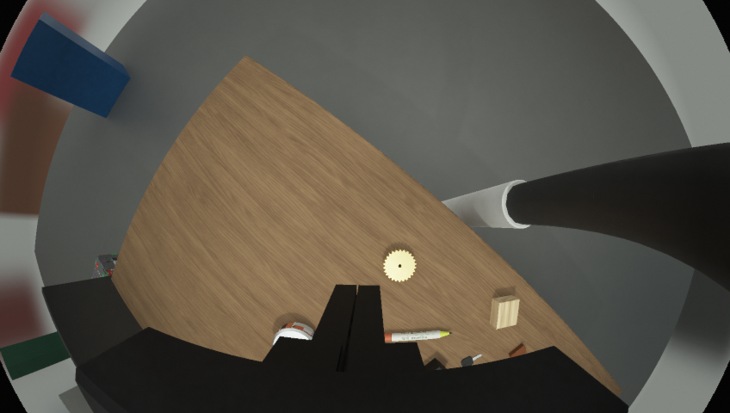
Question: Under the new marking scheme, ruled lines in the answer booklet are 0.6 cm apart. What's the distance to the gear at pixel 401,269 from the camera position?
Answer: 38.6 cm from the camera.

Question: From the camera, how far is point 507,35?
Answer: 138.3 cm or so.

